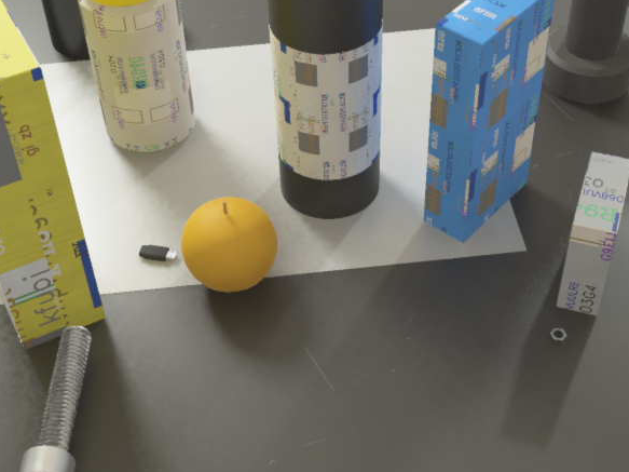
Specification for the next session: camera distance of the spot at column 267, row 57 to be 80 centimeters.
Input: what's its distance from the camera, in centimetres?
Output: 95.1
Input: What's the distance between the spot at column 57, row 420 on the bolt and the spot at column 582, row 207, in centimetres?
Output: 35.3
